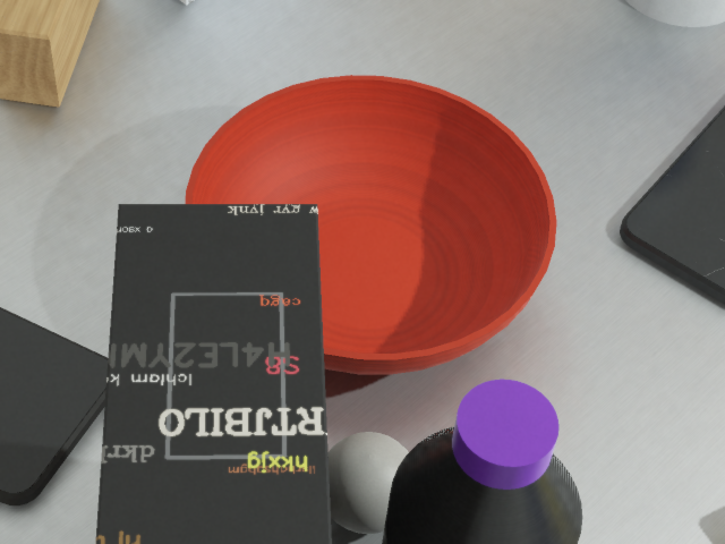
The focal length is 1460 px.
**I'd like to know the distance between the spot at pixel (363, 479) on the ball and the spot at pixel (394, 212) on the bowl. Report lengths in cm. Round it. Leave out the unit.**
17

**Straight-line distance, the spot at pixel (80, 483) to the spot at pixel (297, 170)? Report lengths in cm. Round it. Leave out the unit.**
18

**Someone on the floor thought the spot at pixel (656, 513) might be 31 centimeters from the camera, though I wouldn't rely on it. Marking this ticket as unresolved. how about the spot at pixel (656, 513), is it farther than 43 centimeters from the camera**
Yes

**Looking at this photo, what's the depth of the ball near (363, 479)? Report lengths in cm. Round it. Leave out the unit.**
56

